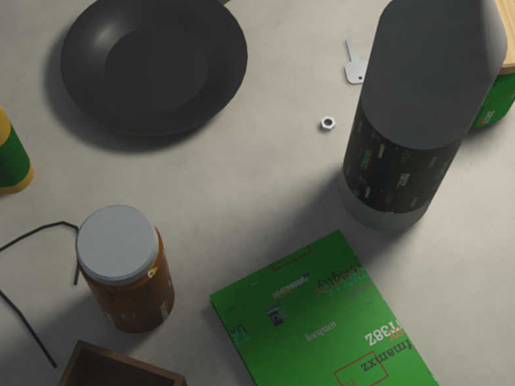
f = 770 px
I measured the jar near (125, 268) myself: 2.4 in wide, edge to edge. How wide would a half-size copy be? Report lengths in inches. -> That would be 1.2 in.
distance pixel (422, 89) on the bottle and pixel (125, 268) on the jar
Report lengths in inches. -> The distance from pixel (422, 89) on the bottle to pixel (125, 268) on the jar is 9.5 in.
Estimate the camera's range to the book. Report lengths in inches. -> The distance between the lens and the book is 25.8 in.
